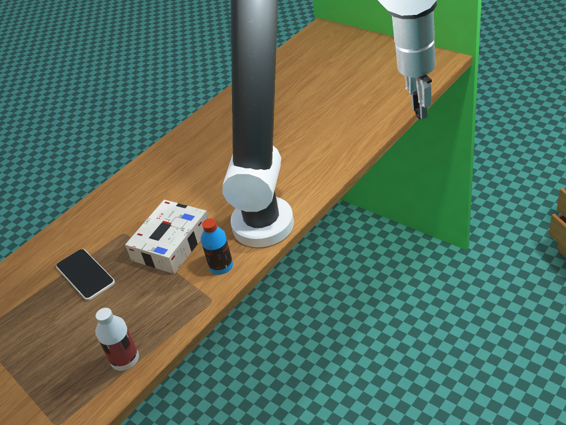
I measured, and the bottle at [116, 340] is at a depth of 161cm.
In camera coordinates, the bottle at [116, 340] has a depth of 161cm.
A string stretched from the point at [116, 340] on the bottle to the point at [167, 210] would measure 47cm.
